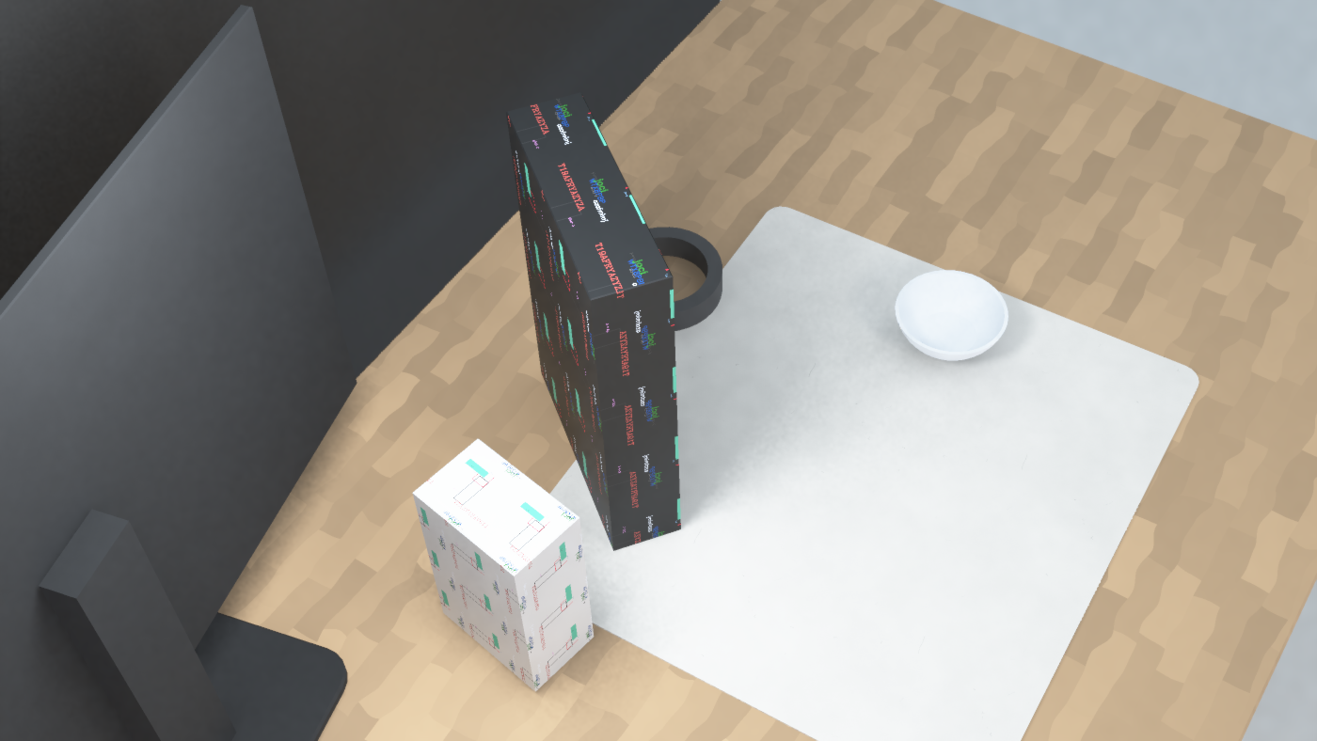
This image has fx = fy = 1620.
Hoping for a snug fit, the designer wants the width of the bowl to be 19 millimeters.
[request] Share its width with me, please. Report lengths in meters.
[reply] 0.092
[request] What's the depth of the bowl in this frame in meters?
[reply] 1.38
